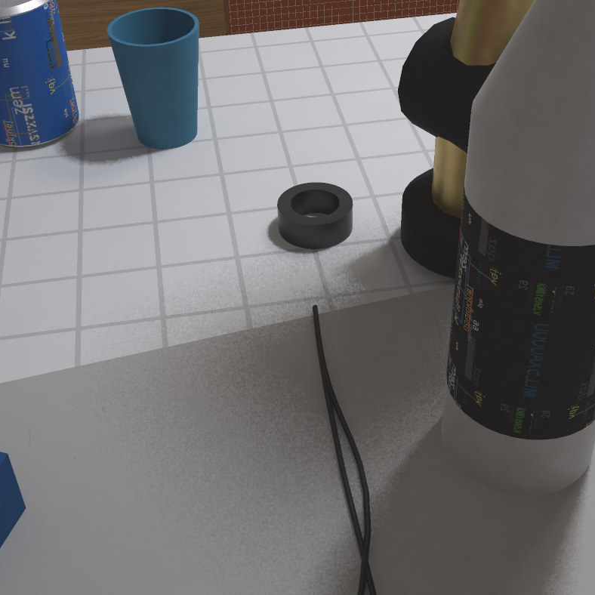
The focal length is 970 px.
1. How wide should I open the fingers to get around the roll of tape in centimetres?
4.7 centimetres
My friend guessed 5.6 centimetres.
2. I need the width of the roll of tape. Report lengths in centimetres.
4.7 centimetres
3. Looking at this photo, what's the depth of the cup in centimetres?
68.1 centimetres
